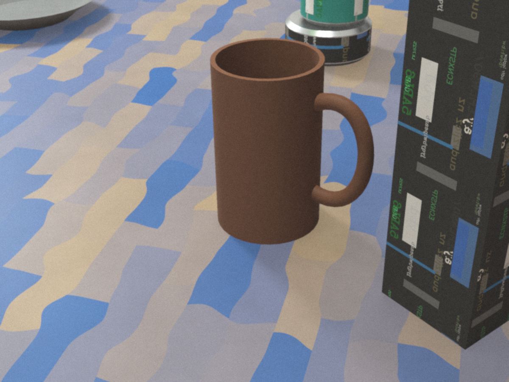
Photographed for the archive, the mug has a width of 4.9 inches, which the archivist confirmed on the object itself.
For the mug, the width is 4.9 inches.
